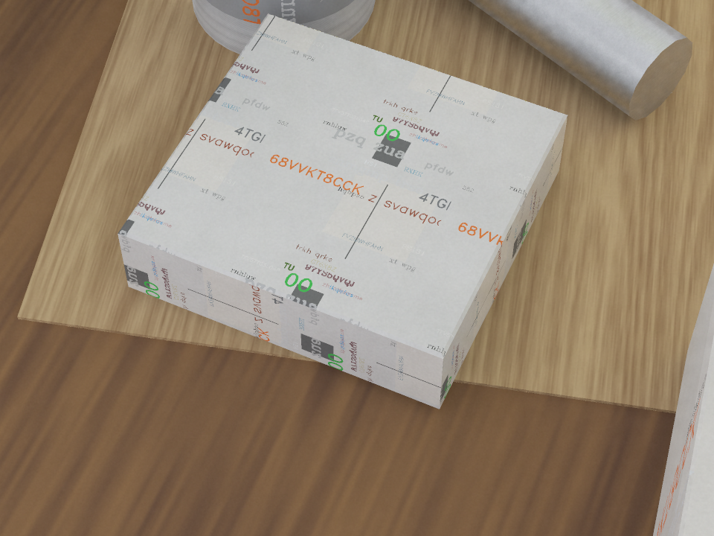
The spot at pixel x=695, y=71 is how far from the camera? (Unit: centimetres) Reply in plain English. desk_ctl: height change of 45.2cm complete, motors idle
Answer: 47.3cm.
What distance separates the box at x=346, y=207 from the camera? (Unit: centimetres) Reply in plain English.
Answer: 41.3cm or so.
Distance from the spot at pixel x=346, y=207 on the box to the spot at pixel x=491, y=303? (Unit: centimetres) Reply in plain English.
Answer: 4.6cm
